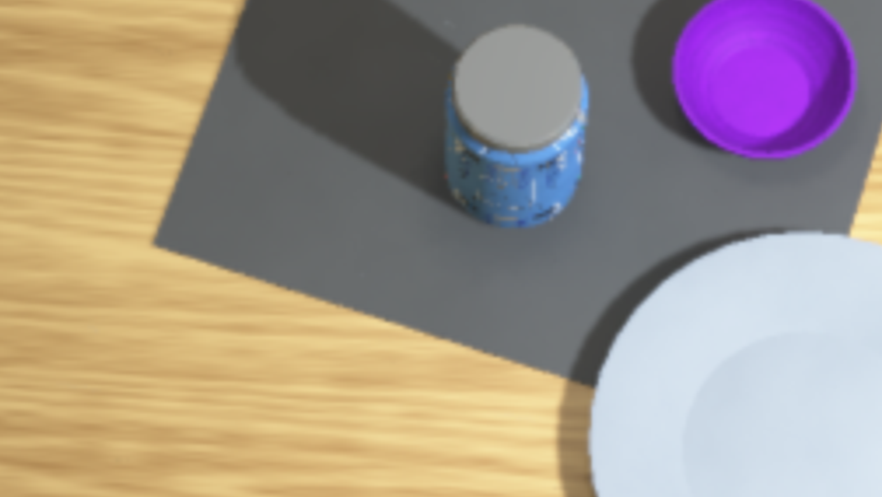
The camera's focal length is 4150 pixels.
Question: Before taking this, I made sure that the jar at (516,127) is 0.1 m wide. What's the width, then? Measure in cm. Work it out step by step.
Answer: Physical span: about 10.0 cm (given)
There's nothing to calculate: the width is 10.0 cm.
